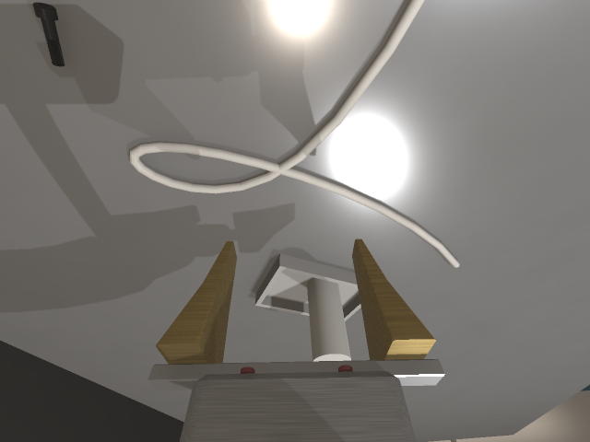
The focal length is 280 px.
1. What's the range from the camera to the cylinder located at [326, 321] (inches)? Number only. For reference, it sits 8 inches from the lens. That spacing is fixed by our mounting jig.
8
